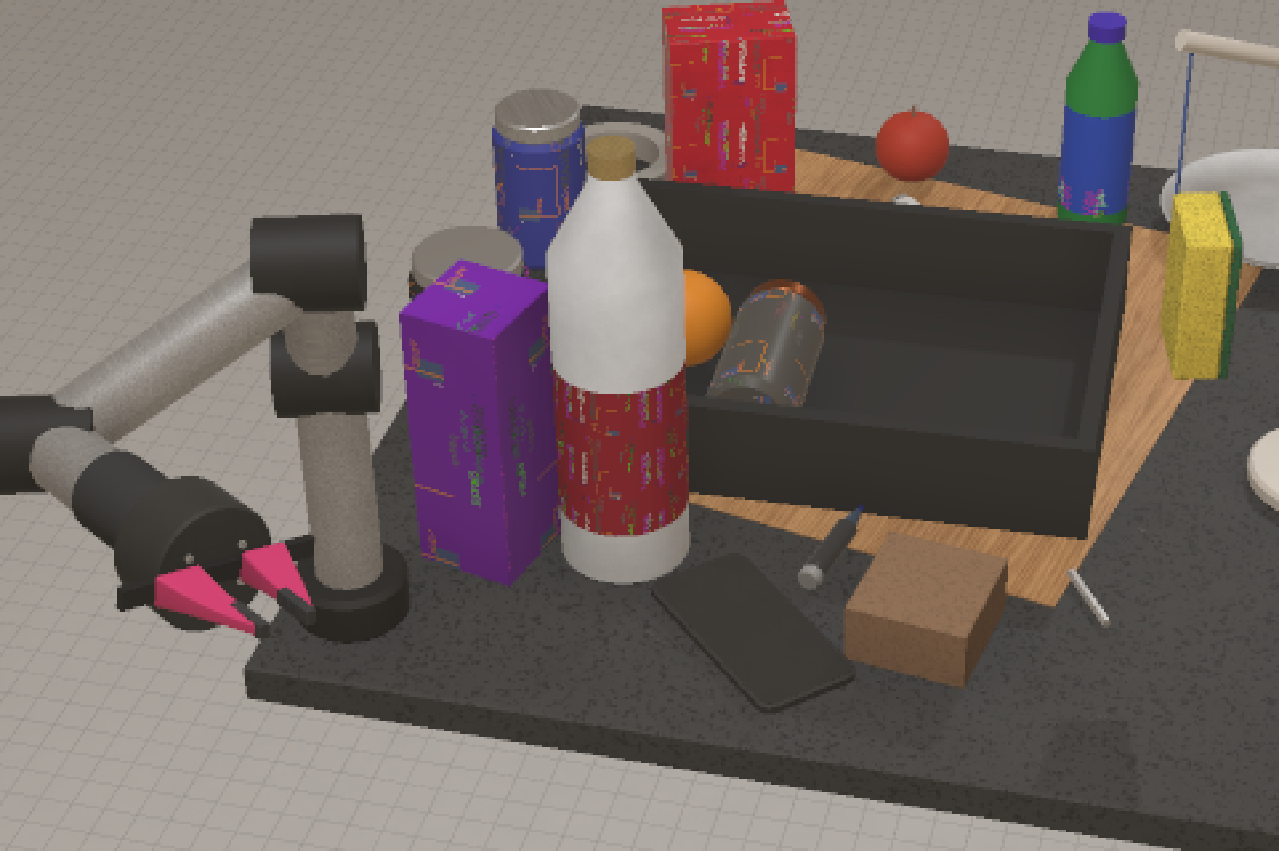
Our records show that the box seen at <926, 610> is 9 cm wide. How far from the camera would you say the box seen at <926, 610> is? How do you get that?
Actual size ≈ 9.0 cm (from the question)
Edges: (856, 590), (995, 626)
Size in pixels = √((995 - 856)² + (626 - 590)²) = 144 px
Focal length ≈ 2660 px
Distance from the camera = focal length × actual size / size in pixels = 2660 × 9.0 / 144 = 166.2 cm
